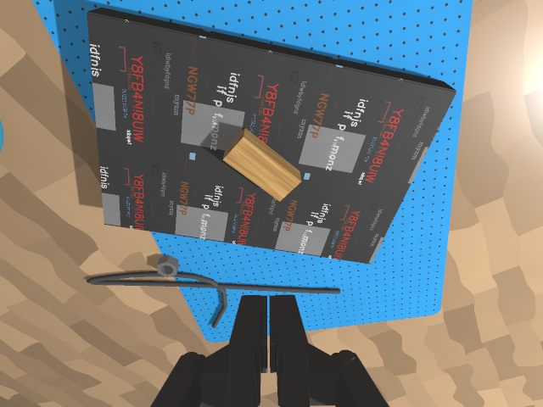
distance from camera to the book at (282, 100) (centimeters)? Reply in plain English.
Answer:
About 24.7 centimetres.
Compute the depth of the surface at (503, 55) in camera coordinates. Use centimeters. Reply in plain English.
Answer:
Estimated at 25.3 centimetres.
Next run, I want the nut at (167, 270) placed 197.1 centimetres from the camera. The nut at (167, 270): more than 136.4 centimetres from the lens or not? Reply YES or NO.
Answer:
NO
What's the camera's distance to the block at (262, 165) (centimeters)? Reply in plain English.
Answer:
25.9 centimetres.
